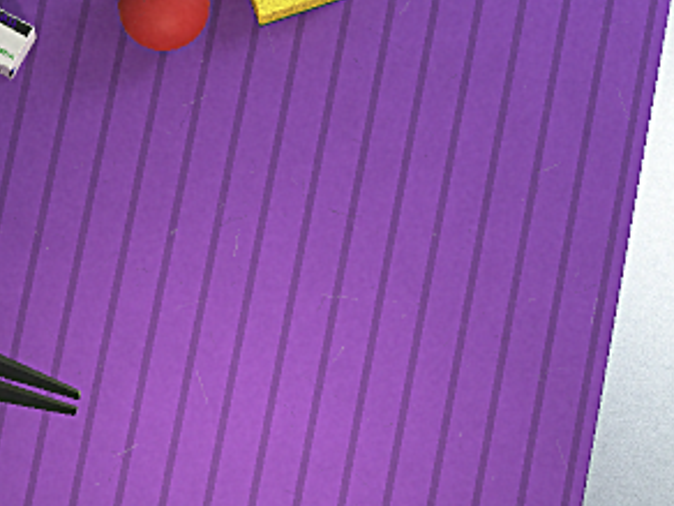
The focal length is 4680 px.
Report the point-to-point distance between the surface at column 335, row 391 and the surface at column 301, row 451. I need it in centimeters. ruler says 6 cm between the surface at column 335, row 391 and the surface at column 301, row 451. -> 6 cm
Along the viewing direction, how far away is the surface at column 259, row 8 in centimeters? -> around 404 cm
